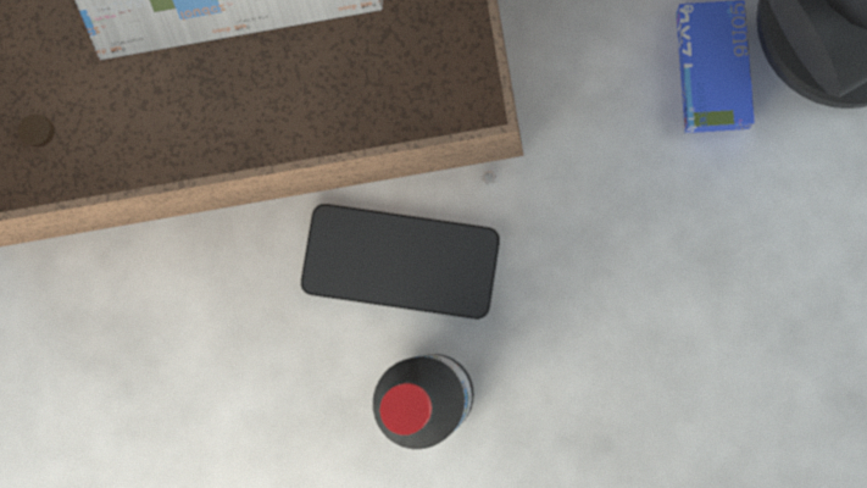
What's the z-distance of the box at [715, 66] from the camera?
approx. 4.2ft
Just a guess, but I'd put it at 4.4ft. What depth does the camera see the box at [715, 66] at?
approx. 4.2ft
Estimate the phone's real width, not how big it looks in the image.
approx. 0.2ft
